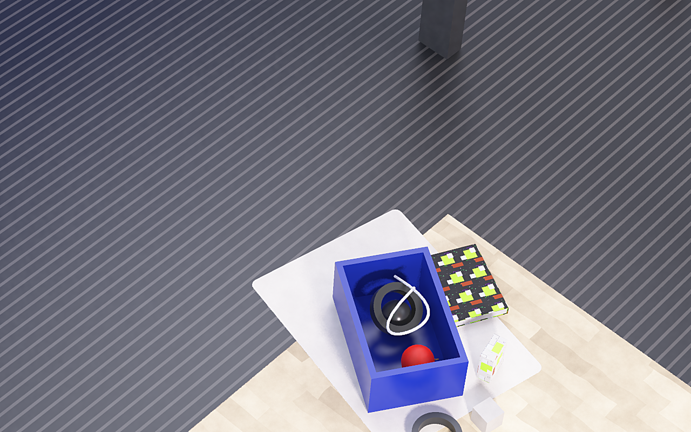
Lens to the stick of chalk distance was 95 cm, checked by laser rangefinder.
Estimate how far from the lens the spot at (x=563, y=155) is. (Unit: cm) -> The spot at (x=563, y=155) sits 501 cm from the camera.
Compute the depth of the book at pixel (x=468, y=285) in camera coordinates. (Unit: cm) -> The z-distance from the camera to the book at pixel (x=468, y=285) is 367 cm.
